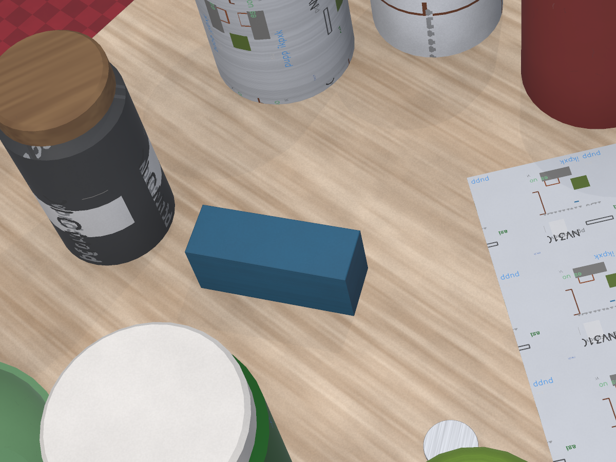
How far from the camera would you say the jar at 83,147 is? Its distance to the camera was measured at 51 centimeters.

51 centimeters

